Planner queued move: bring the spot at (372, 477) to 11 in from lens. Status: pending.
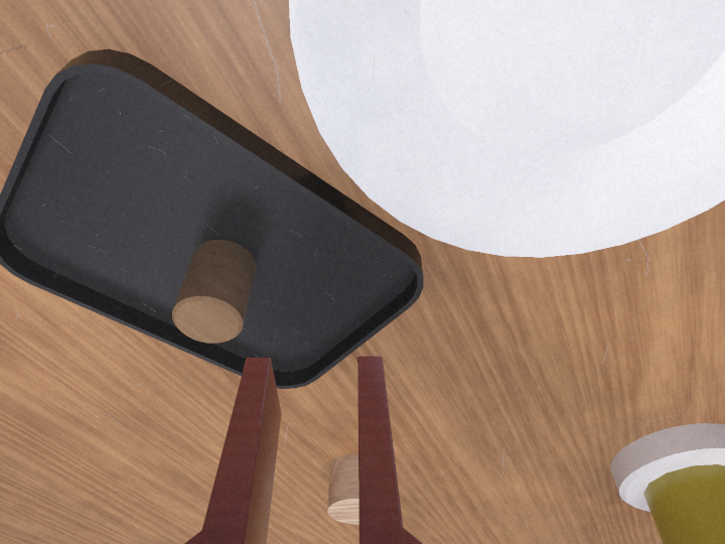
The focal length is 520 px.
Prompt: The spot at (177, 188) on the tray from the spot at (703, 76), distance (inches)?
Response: Roughly 7.7 in

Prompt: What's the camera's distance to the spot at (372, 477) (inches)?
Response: Roughly 3.7 in

